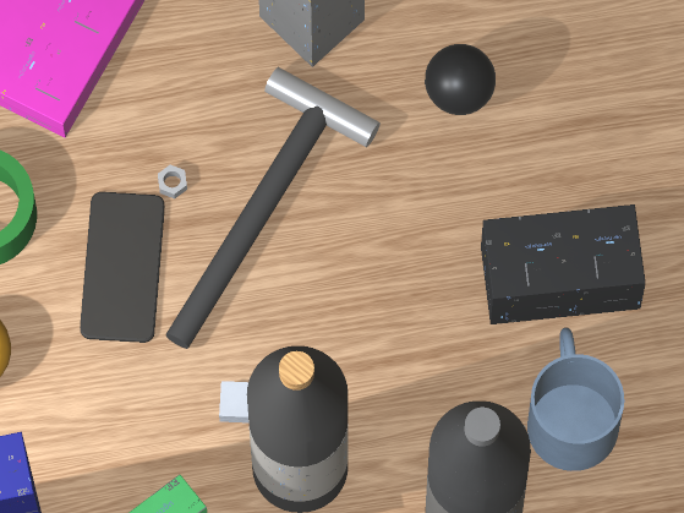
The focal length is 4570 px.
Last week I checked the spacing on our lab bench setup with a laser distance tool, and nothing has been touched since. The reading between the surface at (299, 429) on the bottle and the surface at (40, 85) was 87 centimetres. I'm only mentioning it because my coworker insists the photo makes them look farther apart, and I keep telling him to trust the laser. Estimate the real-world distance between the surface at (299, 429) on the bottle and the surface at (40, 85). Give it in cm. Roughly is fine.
I get 87 centimetres.
